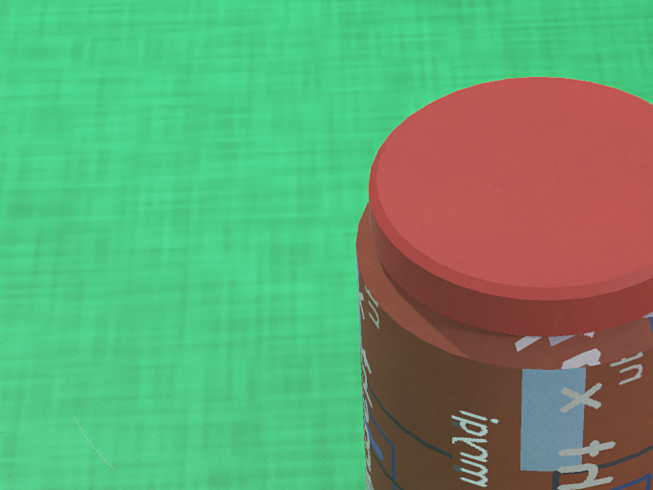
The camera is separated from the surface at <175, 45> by 806mm.
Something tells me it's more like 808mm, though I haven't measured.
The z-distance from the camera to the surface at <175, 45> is 806mm.
